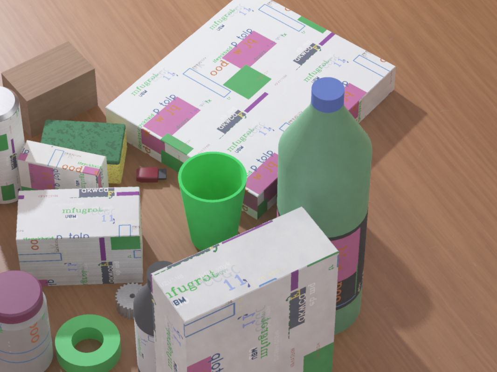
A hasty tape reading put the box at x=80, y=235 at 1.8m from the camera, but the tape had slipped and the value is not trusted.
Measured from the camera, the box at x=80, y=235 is 1.82m away.
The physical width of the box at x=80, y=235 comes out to 0.13m.
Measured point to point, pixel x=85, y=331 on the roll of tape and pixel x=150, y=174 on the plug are 0.22m apart.
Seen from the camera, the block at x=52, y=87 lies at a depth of 1.99m.
